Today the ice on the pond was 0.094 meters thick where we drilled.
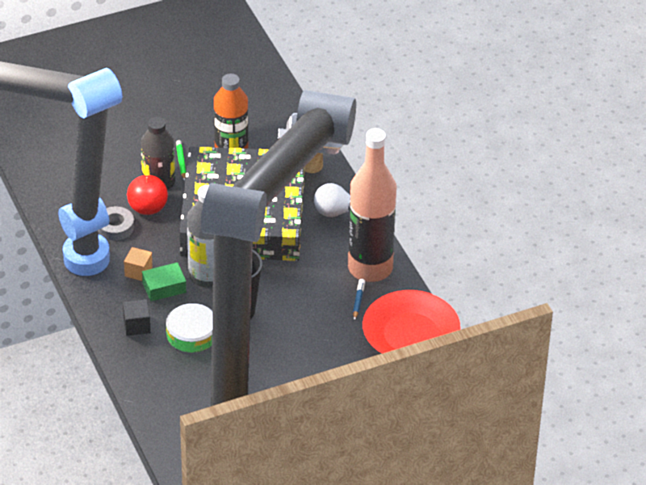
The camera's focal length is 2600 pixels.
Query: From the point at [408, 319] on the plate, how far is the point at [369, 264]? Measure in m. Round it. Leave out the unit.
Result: 0.1
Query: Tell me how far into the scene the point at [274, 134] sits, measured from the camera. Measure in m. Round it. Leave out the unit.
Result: 4.6
